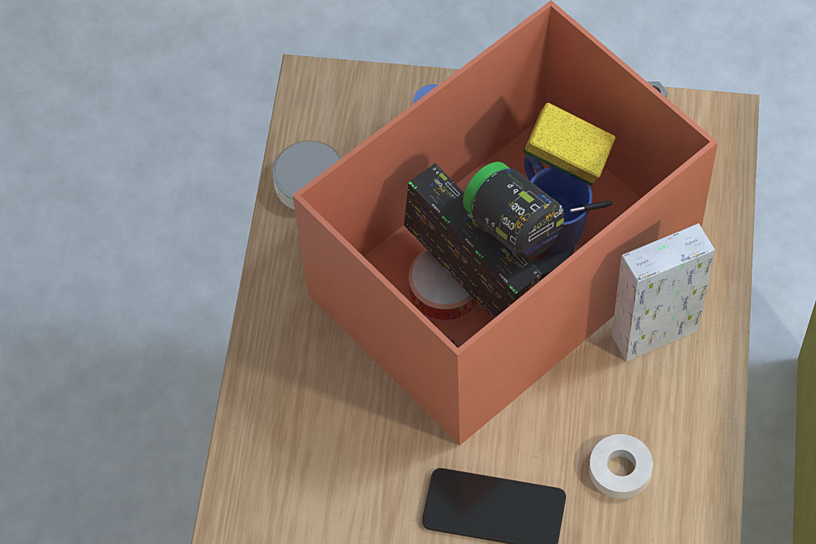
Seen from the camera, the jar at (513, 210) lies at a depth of 2.08m.
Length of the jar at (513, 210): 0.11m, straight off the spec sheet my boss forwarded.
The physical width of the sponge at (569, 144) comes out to 0.06m.
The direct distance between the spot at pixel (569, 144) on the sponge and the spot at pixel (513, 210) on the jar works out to 0.15m.
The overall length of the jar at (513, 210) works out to 0.11m.
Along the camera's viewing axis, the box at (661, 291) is 2.1m out.
